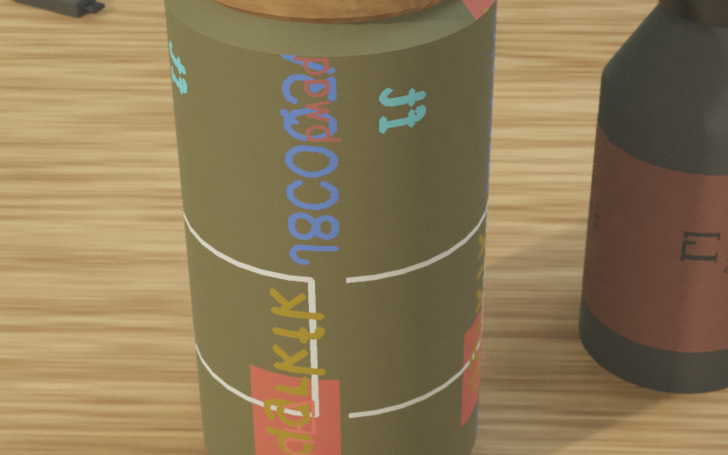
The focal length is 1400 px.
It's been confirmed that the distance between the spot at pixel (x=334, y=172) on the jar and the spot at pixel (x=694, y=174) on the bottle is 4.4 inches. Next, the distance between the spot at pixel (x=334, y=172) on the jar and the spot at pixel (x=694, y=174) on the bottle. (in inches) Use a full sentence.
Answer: The Euclidean distance from the spot at pixel (x=334, y=172) on the jar to the spot at pixel (x=694, y=174) on the bottle measures 4.4 inches.
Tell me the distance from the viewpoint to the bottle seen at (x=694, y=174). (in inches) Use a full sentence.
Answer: The scene depth at the bottle seen at (x=694, y=174) is 14.2 inches.
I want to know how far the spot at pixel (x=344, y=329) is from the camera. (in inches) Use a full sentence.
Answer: Relative to the camera, the spot at pixel (x=344, y=329) sits at a depth of 12.5 inches.
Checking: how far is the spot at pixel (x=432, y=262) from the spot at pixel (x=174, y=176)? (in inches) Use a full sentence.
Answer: The segment joining the spot at pixel (x=432, y=262) and the spot at pixel (x=174, y=176) has a length of 8 inches.
